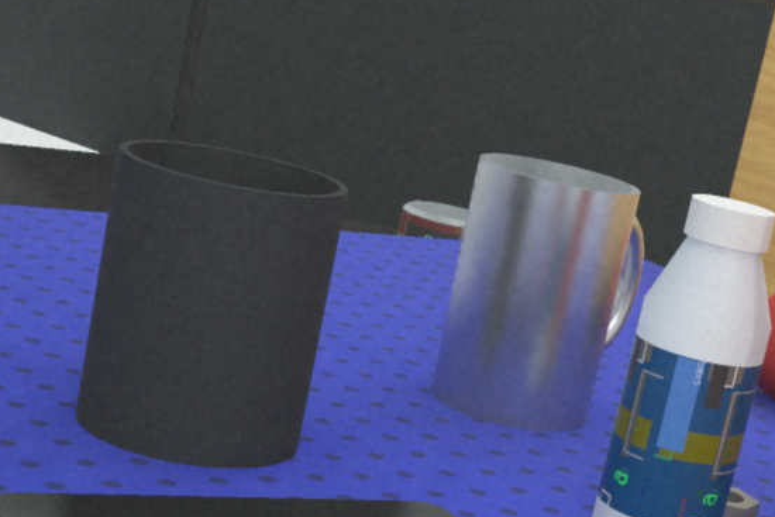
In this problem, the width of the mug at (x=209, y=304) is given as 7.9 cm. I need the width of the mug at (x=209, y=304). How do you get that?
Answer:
True span = 7.9 cm (as stated)
No estimate is needed, so the answer is 7.9 cm.
